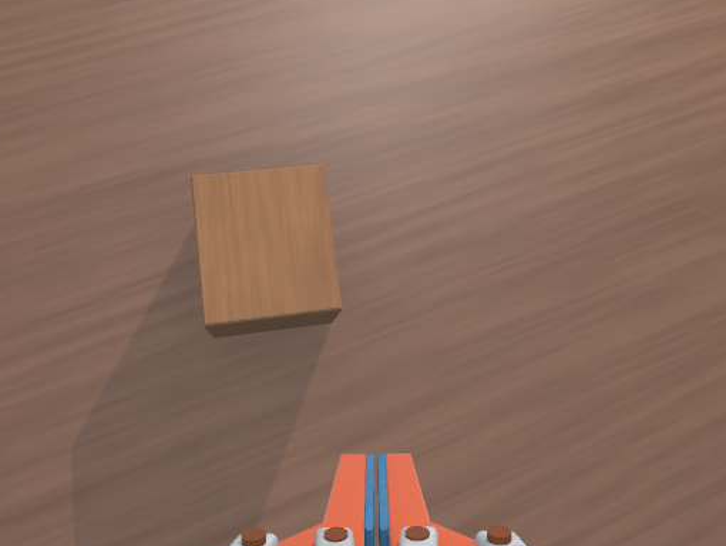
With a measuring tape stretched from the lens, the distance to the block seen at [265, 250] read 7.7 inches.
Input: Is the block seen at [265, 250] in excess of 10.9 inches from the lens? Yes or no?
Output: no
